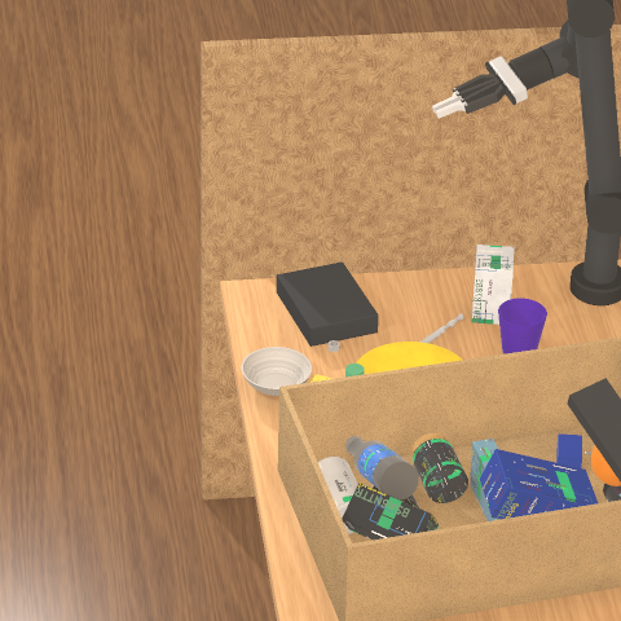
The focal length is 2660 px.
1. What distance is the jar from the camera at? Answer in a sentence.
That's 421 centimetres.
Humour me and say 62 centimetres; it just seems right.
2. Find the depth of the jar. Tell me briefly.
Roughly 421 centimetres.
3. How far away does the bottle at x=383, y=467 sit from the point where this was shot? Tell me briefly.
402 centimetres from the camera.
